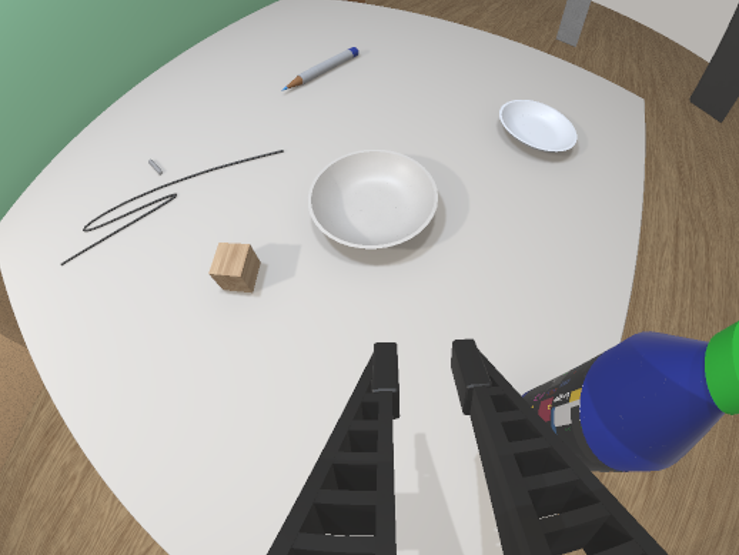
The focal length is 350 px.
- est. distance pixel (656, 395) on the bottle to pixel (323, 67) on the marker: 19.7 in
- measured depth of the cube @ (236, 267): 10.3 in
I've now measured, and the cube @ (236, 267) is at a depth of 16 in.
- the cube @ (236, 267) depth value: 16 in
